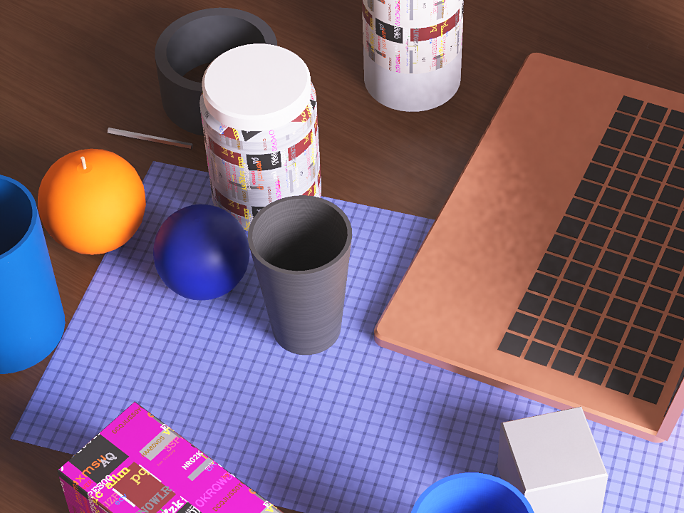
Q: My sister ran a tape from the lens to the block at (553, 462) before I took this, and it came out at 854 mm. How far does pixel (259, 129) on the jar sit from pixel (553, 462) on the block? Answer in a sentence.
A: It comes to 256 mm.
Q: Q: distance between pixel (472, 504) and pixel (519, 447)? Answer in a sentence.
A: I get 56 mm.
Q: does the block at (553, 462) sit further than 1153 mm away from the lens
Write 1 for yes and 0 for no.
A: 0
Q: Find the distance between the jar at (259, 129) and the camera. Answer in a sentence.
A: It's 947 mm away.
